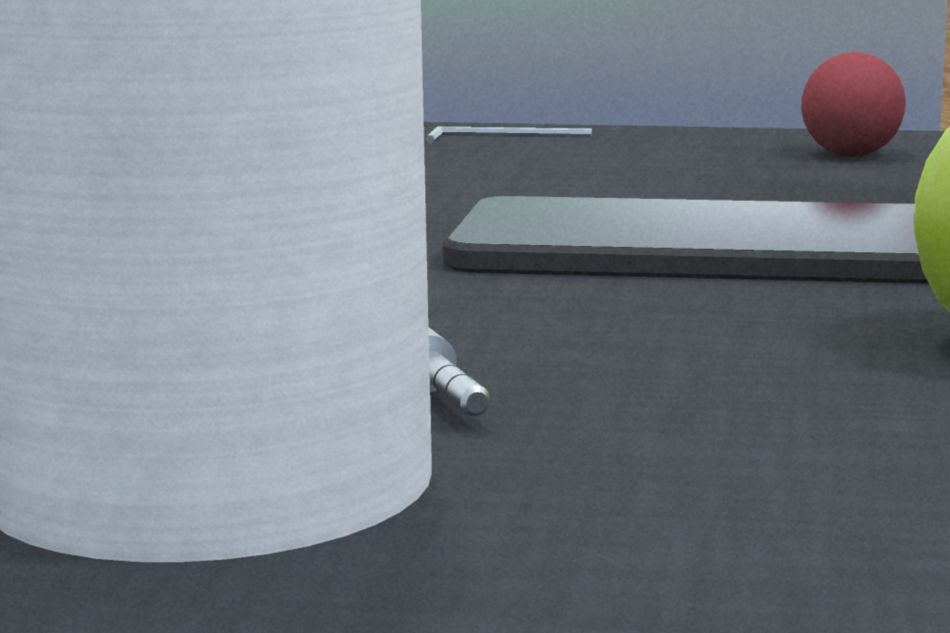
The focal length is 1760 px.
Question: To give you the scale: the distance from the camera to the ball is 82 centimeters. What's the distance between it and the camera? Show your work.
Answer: Distance = 82.0 cm, as given
There's nothing to calculate: the depth is 82.0 cm.
